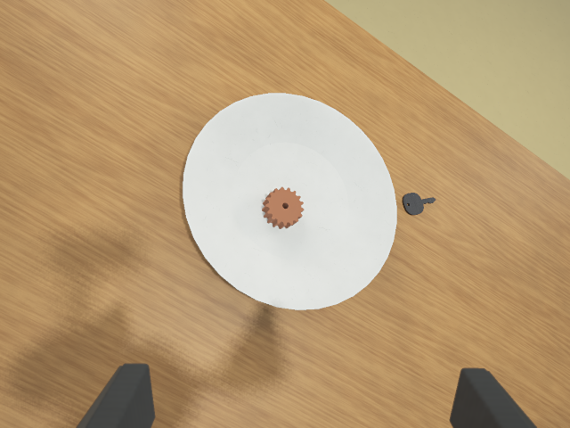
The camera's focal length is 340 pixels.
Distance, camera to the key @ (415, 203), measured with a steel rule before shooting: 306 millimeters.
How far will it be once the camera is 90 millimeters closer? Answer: 216 millimeters
